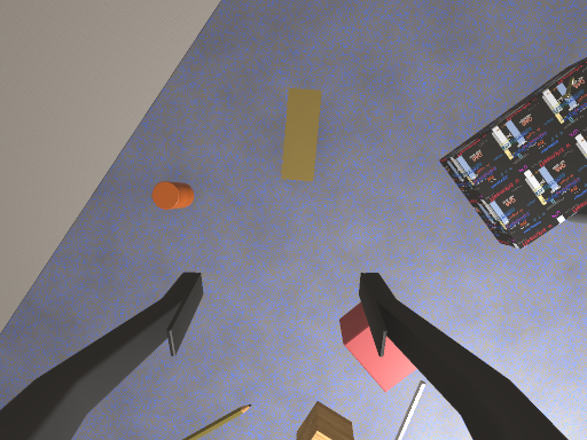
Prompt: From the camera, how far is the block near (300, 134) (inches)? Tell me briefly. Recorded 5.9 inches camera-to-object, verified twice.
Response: Depth: 5.9 inches.

